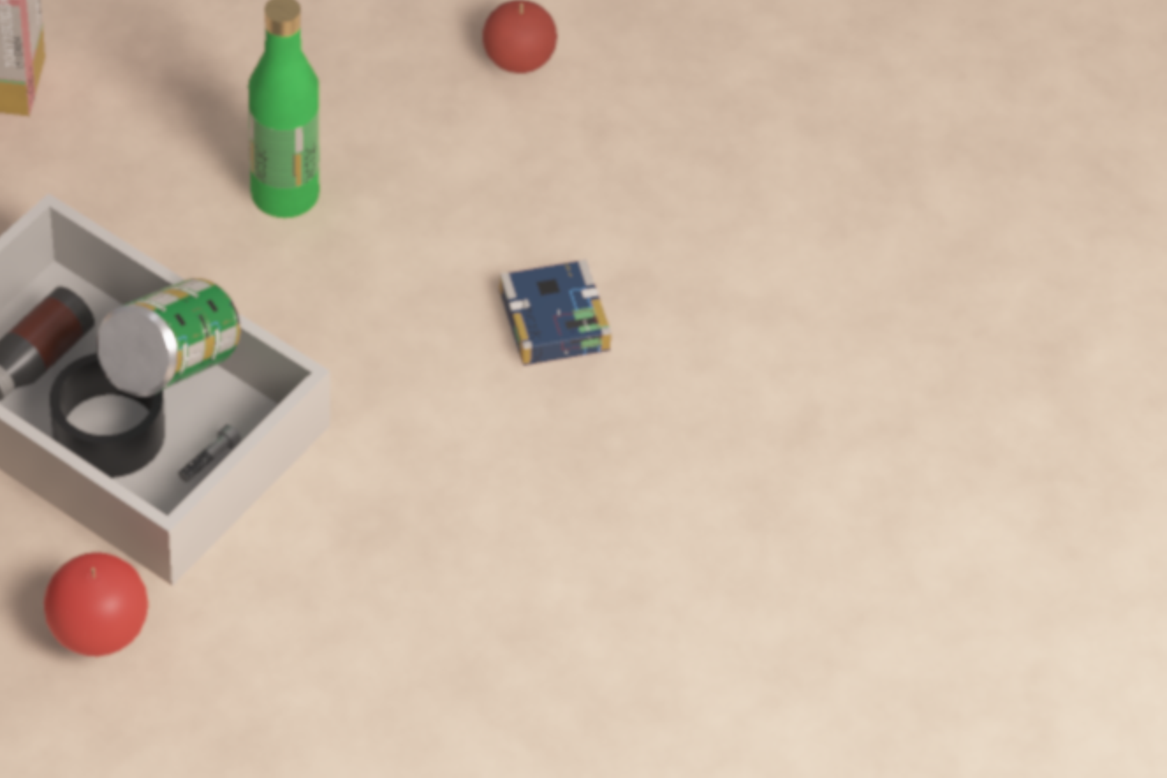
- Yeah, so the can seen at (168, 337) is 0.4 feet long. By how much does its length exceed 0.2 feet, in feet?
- 0.2 feet.
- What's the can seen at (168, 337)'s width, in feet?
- Roughly 0.2 feet.
